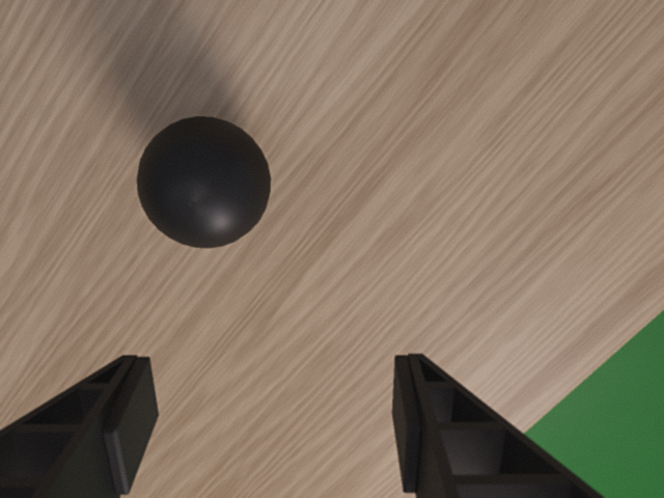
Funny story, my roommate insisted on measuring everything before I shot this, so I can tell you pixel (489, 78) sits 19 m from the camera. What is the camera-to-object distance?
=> It looks closer to 19.1cm, so I'd double-check that 19 m.
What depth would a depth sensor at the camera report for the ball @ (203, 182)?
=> 16.3cm
